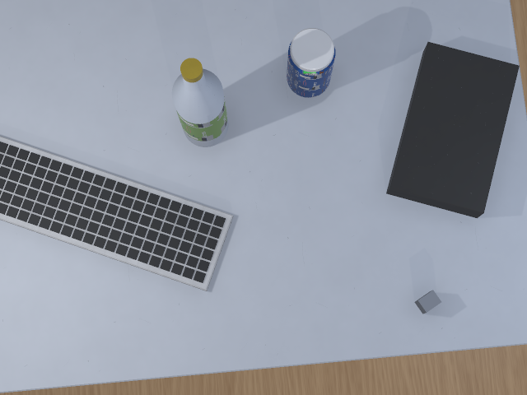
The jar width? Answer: 0.07 meters
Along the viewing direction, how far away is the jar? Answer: 1.45 meters
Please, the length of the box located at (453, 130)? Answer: 0.26 meters
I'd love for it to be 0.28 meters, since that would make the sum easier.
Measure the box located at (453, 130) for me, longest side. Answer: 0.26 meters
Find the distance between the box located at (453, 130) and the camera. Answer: 1.53 meters
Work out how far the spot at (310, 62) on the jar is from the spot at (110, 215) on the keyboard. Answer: 0.41 meters
